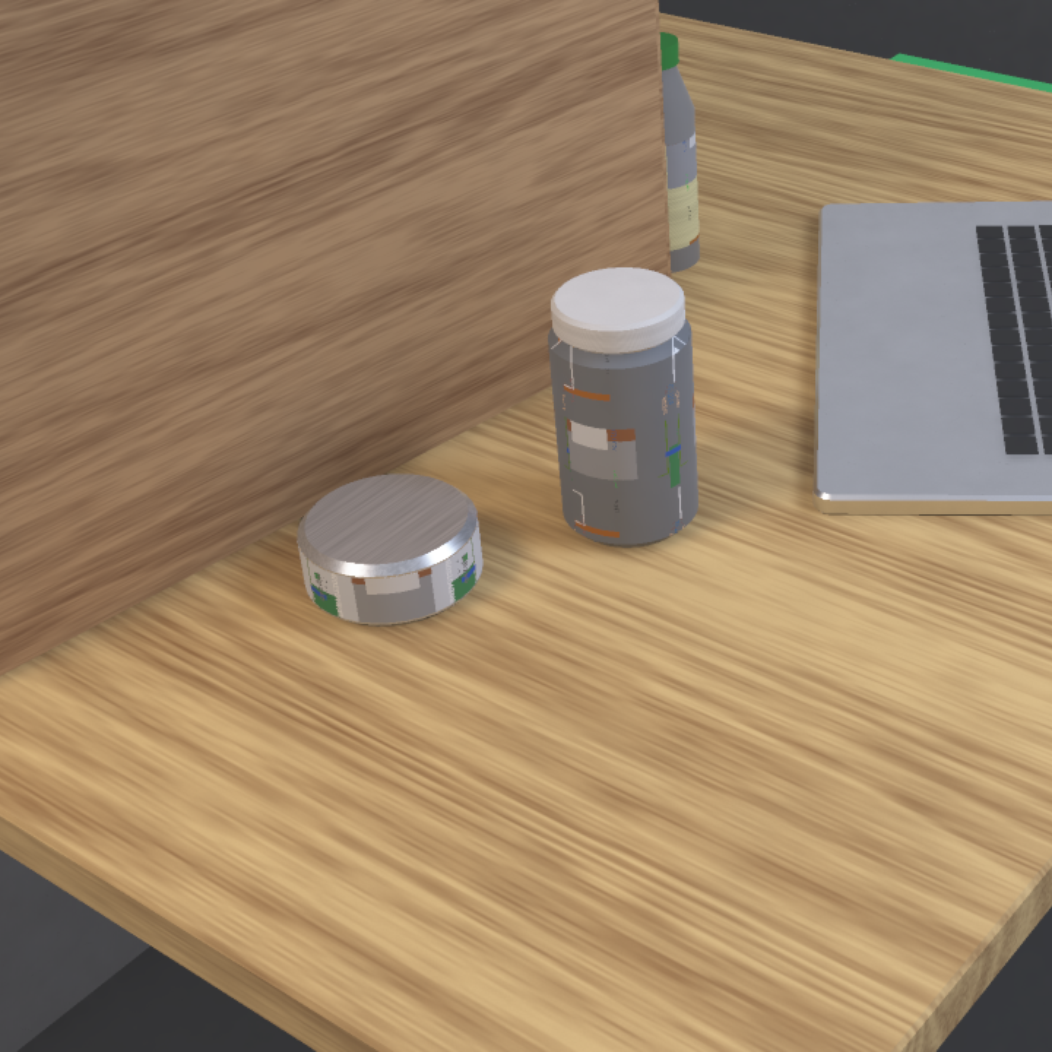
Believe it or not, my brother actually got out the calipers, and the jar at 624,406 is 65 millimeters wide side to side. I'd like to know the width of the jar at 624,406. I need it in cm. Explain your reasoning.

Physical size = 6.5 cm (as stated)
No estimate is needed, so the answer is 6.5 cm.
